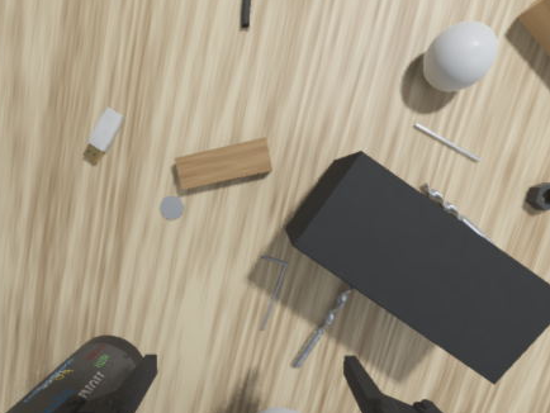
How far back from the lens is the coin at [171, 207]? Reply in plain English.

Around 0.255 m.

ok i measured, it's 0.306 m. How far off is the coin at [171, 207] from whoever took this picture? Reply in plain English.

That's given as 0.306 m.

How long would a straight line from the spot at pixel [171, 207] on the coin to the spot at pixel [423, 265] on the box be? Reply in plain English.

0.229 m

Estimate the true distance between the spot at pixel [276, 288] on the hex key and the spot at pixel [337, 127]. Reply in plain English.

Straight line: 0.17 m.

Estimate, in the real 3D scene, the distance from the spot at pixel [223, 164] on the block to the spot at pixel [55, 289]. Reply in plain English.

0.231 m

